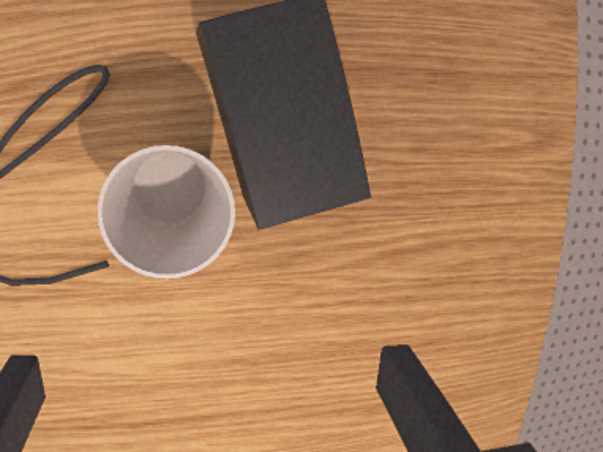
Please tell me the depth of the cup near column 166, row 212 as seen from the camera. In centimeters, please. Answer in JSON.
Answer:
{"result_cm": 42.1}
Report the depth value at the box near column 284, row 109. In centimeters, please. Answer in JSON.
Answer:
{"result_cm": 32.8}
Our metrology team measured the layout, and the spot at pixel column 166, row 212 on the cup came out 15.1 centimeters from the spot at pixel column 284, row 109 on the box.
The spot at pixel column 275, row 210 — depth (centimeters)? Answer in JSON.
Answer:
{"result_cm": 34.6}
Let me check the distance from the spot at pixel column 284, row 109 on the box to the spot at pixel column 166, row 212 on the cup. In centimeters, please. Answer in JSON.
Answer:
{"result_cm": 15.1}
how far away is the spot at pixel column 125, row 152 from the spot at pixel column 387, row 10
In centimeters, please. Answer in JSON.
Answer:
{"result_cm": 24.8}
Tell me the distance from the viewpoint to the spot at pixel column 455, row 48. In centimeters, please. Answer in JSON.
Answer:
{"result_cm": 43.9}
